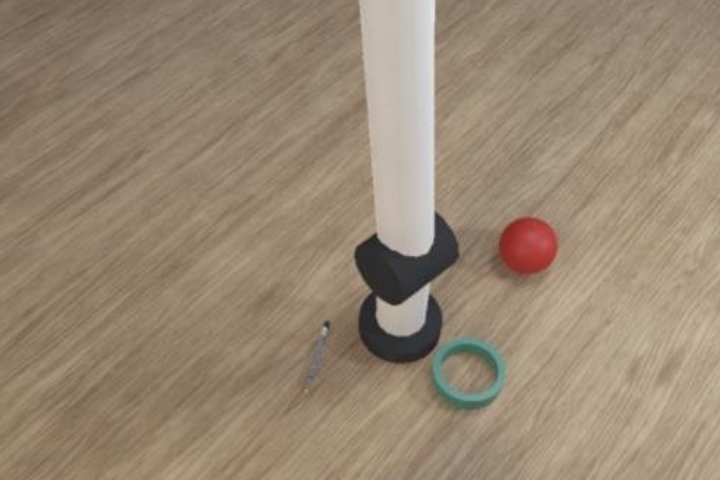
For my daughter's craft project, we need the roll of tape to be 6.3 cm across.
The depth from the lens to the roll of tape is 102.9 cm.
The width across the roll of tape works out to 9.4 cm.
